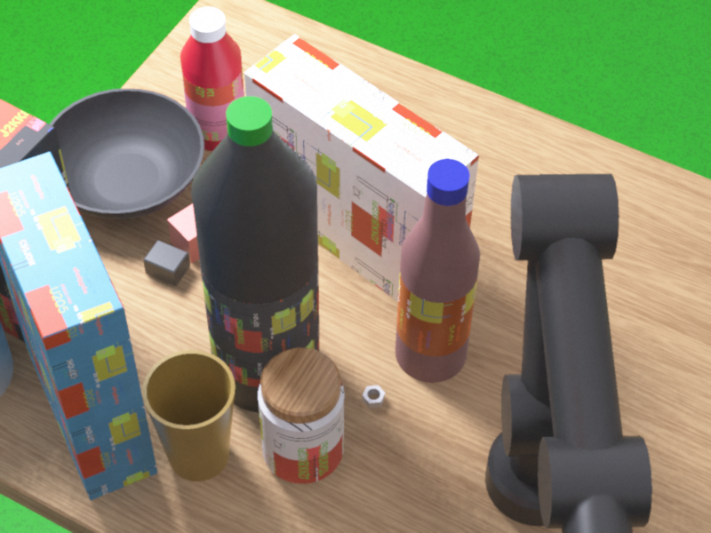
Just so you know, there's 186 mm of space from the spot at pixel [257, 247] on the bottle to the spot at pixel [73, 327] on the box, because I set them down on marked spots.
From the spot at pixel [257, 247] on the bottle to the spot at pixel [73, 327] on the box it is 186 mm.
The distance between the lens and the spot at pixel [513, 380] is 1418 mm.
